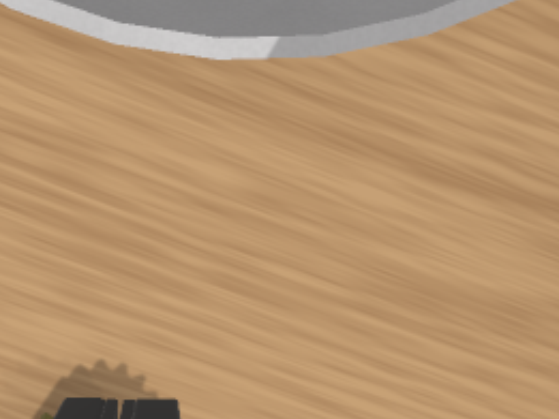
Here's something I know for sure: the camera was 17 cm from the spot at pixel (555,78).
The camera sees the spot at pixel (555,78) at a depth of 17 cm.
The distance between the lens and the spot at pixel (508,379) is 18 cm.
